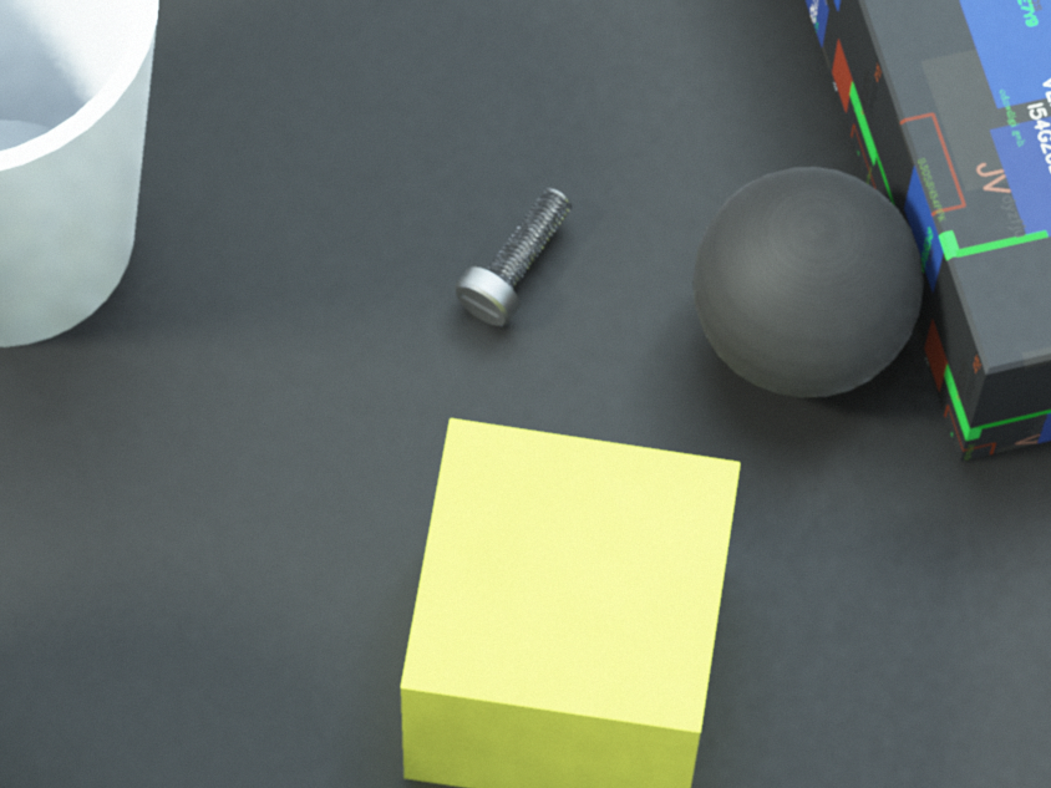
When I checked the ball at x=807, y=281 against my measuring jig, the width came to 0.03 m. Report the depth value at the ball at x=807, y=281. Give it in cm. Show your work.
Physical span: about 3.0 cm (as stated)
Opposite edges: (726, 201), (888, 363)
Span in the image = sqrt((888 - 726)^2 + (363 - 201)^2) = 229 px
Focal length: about 3740 px
Depth = focal length * physical span / span in the image = 3740 * 3.0 / 229 = 49.0 cm
